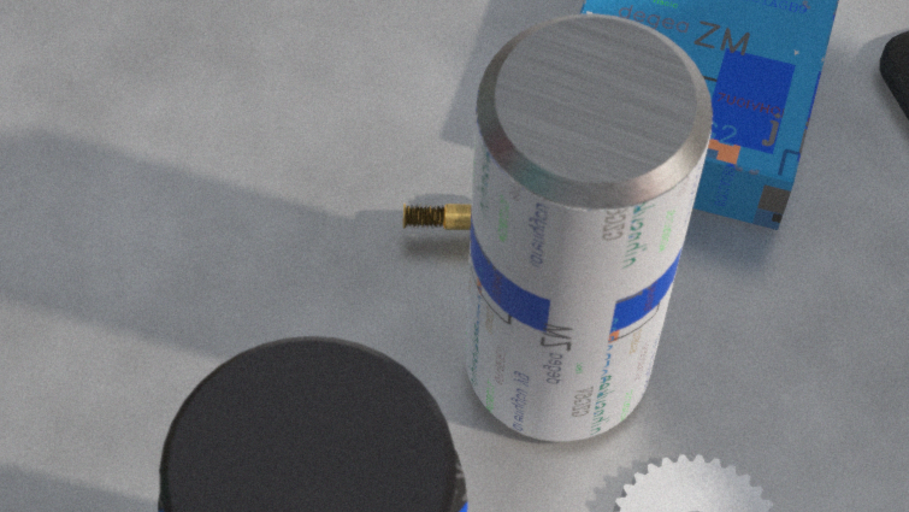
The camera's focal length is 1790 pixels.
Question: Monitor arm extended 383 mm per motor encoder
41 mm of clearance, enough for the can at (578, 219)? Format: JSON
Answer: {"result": false}

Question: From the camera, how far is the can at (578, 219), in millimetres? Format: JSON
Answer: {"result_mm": 394}

